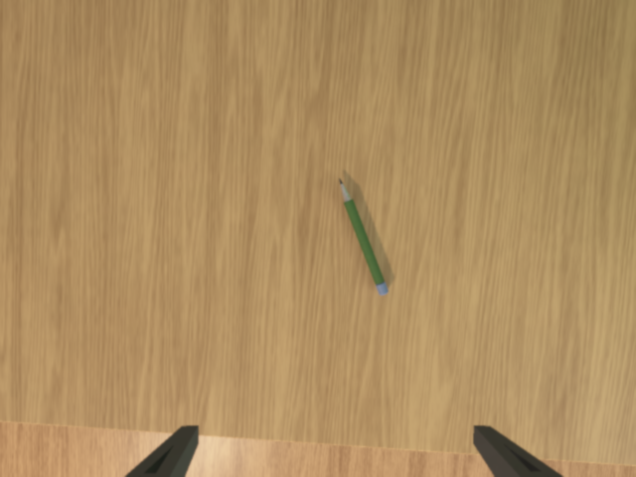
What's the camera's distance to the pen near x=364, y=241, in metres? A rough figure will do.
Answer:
about 0.33m
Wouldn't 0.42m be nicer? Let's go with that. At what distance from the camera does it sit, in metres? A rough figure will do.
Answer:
about 0.33m
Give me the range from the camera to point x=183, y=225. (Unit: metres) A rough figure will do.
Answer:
about 0.34m
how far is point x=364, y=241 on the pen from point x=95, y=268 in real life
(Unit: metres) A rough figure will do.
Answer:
about 0.23m
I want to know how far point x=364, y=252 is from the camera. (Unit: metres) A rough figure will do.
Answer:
about 0.33m
